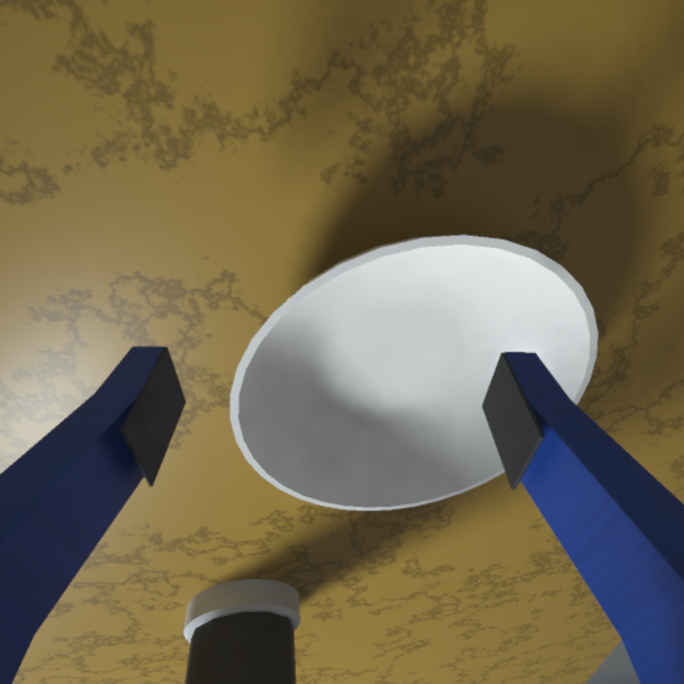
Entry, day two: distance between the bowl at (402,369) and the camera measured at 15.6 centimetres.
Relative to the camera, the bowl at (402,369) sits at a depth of 15.6 centimetres.
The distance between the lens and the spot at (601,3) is 9.7 centimetres.
